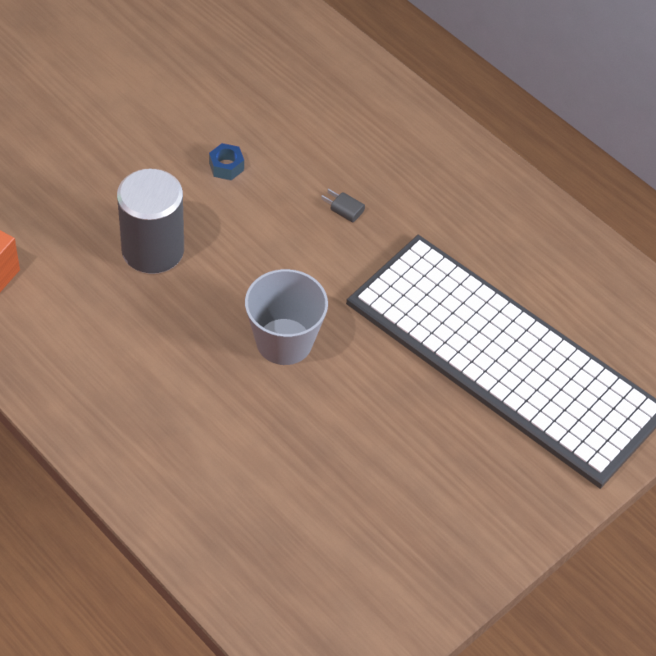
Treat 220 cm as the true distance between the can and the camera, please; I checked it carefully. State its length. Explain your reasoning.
Distance ≈ 220.0 cm (your figure)
Edges: (148, 169), (152, 273)
Apparent span = √((152 - 148)² + (273 - 169)²) = 104 px
Focal length ≈ 1660 px
Real span = distance · apparent span / focal length = 220.0 · 104 / 1660 = 13.8 cm
